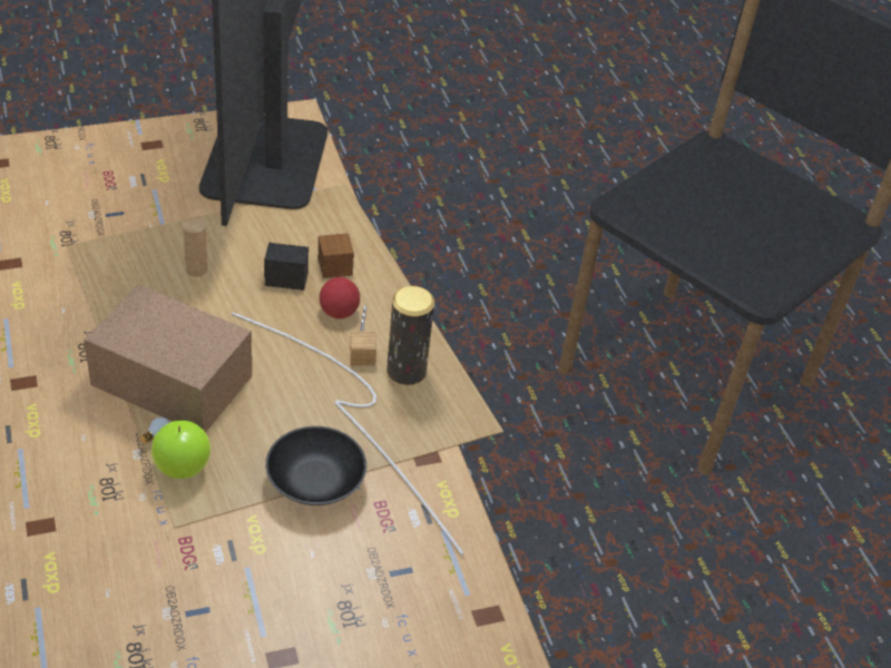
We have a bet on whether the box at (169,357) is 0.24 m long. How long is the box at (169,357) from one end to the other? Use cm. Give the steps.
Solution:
Distance ≈ 165.6 cm
Endpoints: (95, 328), (241, 388)
Apparent size = √((241 − 95)² + (388 − 328)²) = 158 px
Focal length ≈ 1310 px
Real size = distance × apparent size ÷ focal length = 165.6 × 158 ÷ 1310 = 20.0 cm
